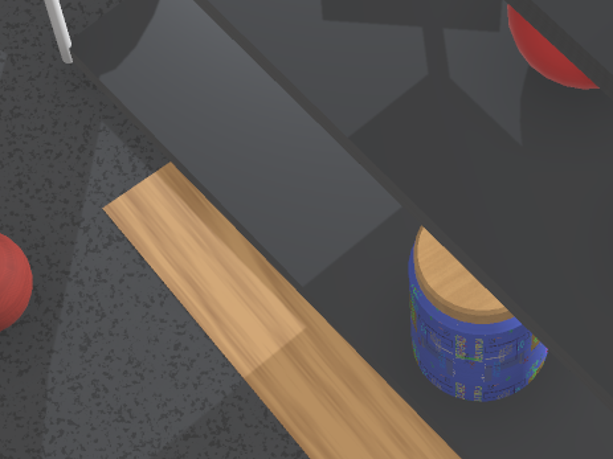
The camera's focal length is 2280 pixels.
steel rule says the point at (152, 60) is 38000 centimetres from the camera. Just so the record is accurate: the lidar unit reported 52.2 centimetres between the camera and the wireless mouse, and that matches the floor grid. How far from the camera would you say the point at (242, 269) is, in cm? 134.5 centimetres
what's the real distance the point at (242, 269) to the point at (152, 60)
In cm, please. 14.5 centimetres
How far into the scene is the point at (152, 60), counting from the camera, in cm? That 38000 centimetres doesn't fit this picture. I'd estimate 139.3 centimetres.
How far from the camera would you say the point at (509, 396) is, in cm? 128.2 centimetres
